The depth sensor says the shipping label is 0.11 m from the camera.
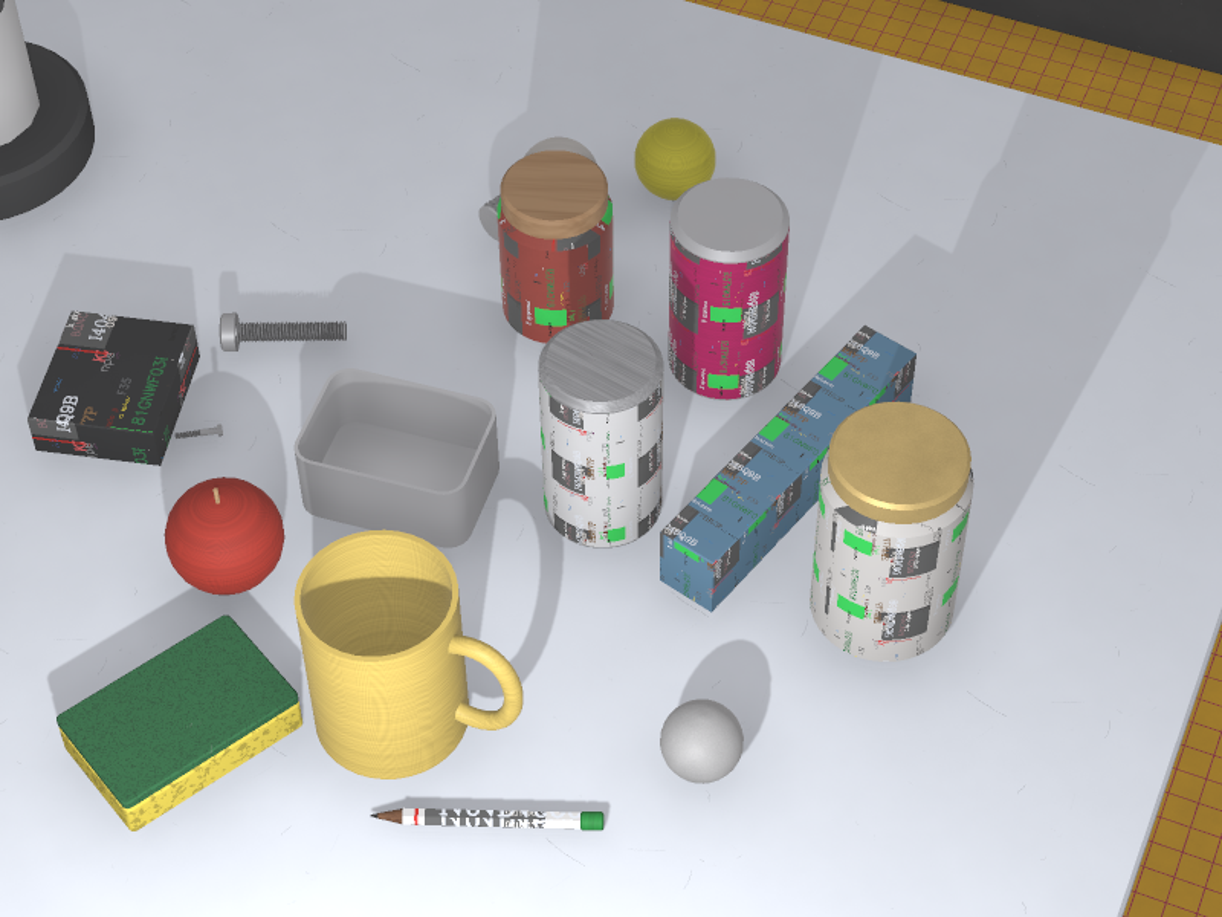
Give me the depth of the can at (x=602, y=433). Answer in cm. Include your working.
Physical span: about 6.4 cm
Edge pixels: (541, 434), (662, 434)
Span in the image = 662 - 541 = 121 px
Focal length: about 2540 px
Depth = focal length * physical span / span in the image = 2540 * 6.4 / 121 = 134.3 cm
